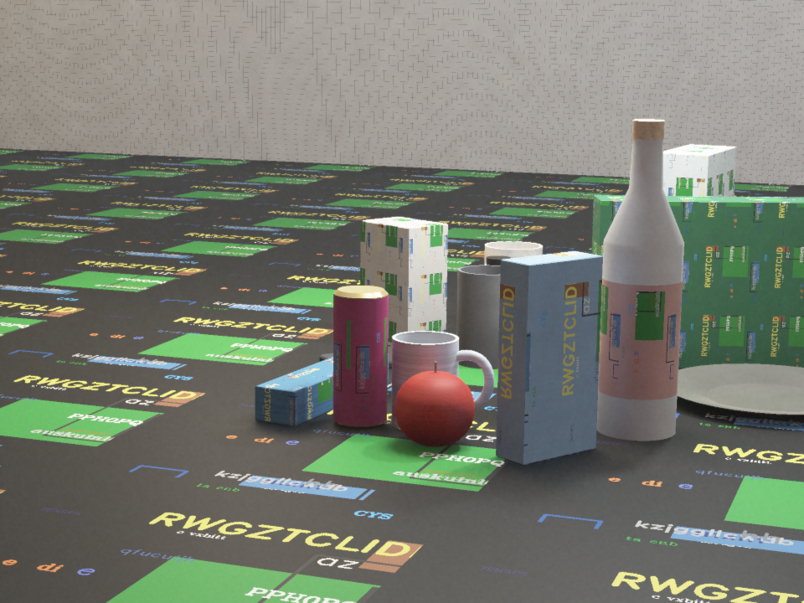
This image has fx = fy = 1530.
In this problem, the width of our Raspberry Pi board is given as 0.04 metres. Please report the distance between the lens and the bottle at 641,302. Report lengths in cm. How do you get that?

Real size ≈ 7.5 cm
Opposite edges: (602, 278), (682, 281)
Apparent size = √((682 - 602)² + (281 - 278)²) = 80 px
Depth = focal length × real size / apparent size = 1530 × 7.5 / 80 = 143.4 cm
